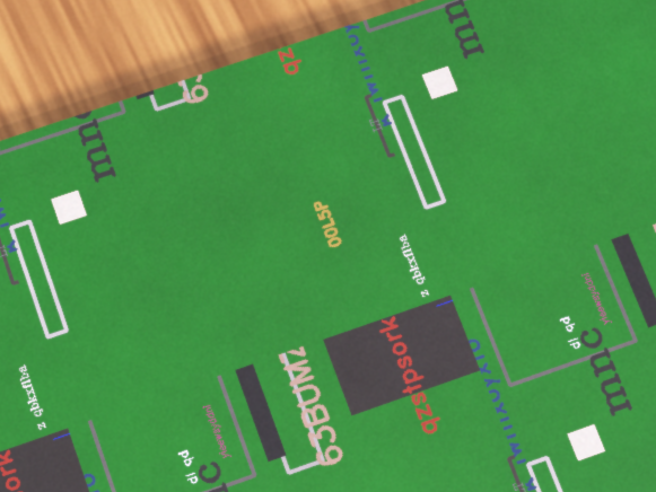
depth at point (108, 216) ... 48 cm
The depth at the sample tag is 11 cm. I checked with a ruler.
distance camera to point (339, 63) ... 49.3 cm
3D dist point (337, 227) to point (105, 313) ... 5.7 cm
